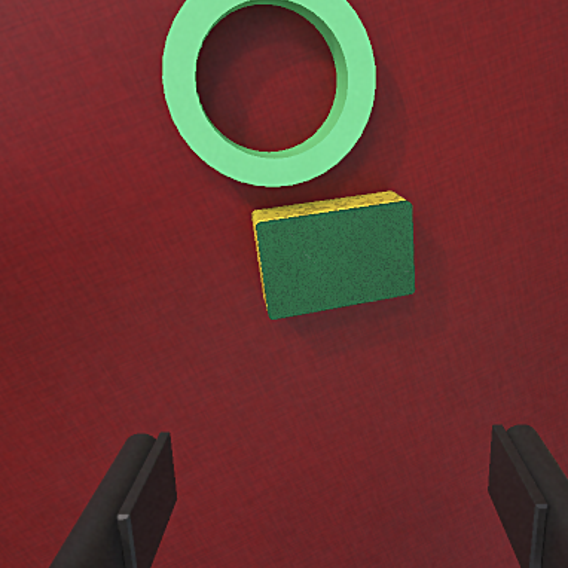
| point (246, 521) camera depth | 38.2 cm |
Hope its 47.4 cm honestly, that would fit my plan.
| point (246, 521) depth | 38.2 cm |
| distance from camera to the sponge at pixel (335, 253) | 27.9 cm |
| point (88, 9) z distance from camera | 24.6 cm |
